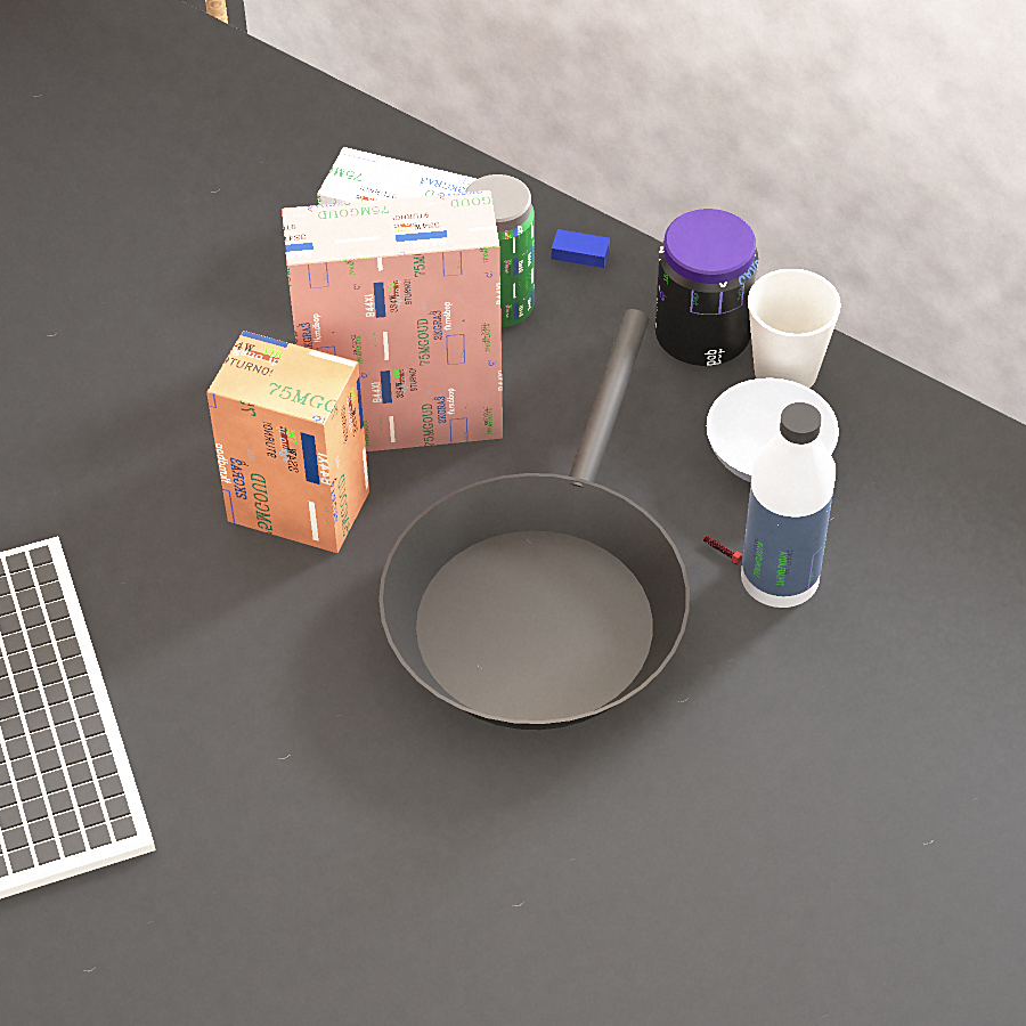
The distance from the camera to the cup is 2.06 m.
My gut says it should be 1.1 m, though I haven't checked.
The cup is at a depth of 2.06 m.
